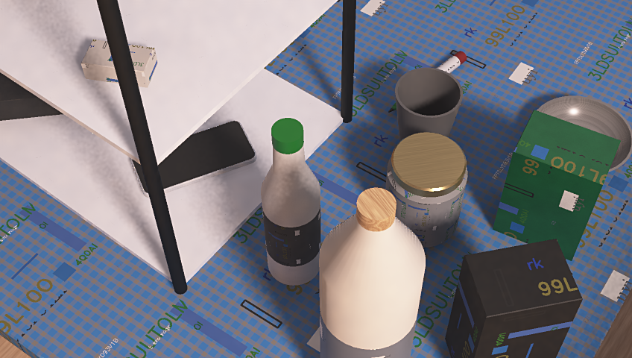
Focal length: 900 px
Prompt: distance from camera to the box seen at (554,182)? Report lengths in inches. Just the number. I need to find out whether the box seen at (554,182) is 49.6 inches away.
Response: 36.5

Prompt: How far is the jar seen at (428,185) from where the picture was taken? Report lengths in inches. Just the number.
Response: 37

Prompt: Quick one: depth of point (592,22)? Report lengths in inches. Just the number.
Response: 49

